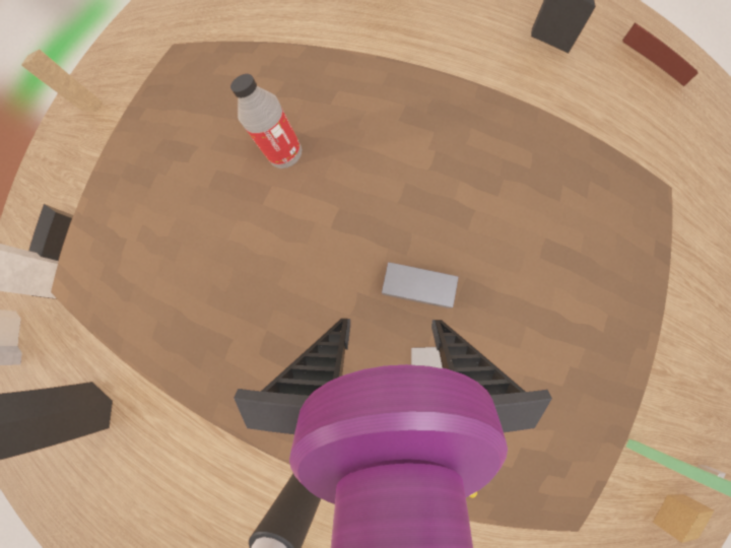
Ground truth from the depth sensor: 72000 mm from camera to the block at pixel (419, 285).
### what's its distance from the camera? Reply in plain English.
Roughly 401 mm. The 72000 mm figure must have the wrong number or unit.

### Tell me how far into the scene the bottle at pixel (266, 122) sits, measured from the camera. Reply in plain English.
The bottle at pixel (266, 122) sits about 354 mm away.

